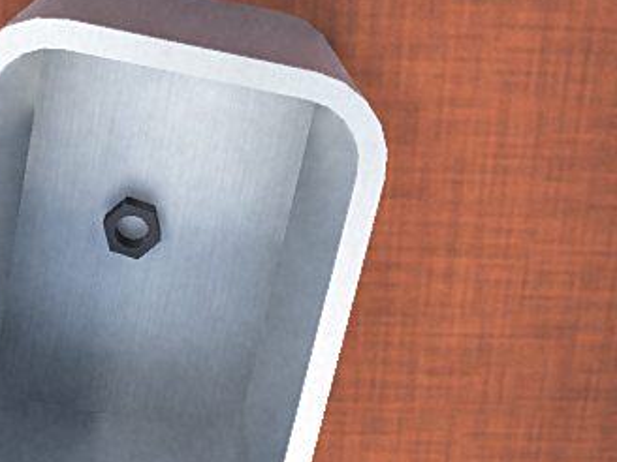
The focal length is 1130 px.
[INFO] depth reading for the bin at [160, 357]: 11.6 inches
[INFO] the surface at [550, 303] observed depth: 11.9 inches
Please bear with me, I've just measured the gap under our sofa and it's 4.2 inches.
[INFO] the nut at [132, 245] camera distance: 11 inches
